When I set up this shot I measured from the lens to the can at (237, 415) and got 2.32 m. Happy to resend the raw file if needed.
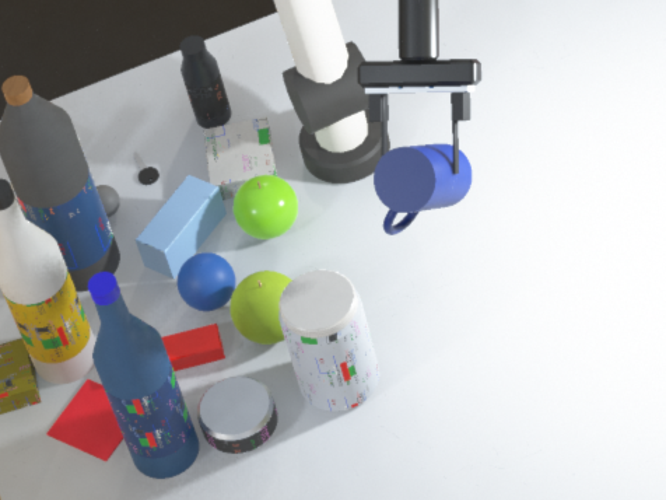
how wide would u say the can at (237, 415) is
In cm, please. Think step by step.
Depth = 232.0 cm (given)
Opposite edges: (201, 427), (273, 403)
Size in pixels = √((273 − 201)² + (427 − 403)²) = 76 px
Focal length ≈ 2660 px
Real size = depth × size in pixels ÷ focal length = 232.0 × 76 ÷ 2660 = 6.6 cm
